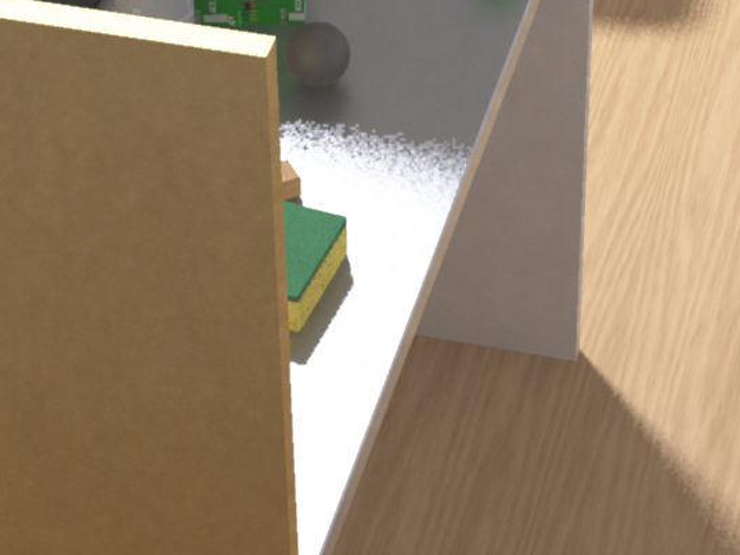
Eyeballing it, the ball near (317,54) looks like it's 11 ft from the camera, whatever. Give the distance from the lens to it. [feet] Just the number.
8.4

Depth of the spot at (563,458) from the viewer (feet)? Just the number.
10.4

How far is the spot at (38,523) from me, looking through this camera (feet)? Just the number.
6.9

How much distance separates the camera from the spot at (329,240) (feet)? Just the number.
7.9

